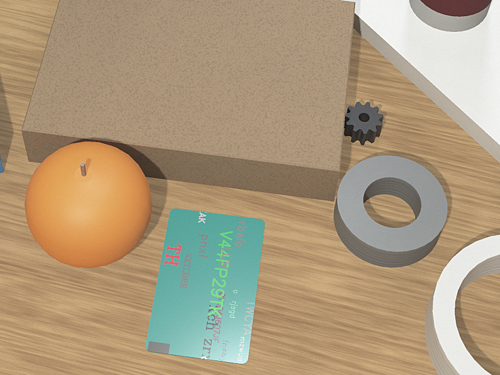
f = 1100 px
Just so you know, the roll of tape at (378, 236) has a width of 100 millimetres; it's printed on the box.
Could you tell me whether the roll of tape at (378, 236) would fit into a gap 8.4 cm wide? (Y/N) N
